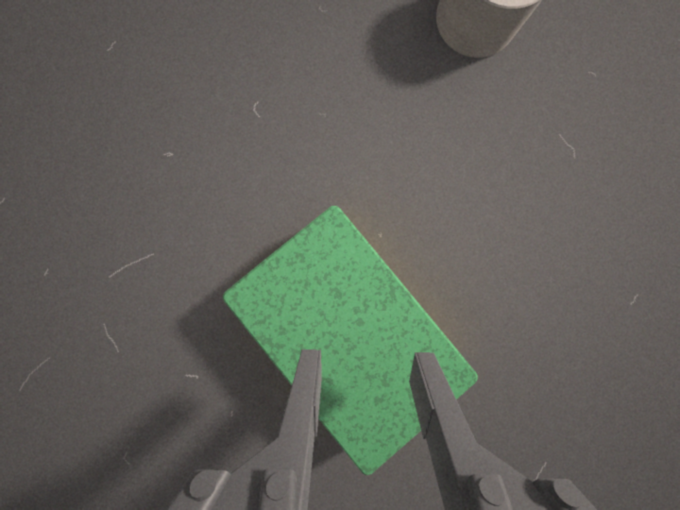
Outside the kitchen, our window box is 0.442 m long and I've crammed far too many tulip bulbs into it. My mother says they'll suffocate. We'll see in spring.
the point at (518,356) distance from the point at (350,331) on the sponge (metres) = 0.095
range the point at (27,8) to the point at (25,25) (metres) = 0.01
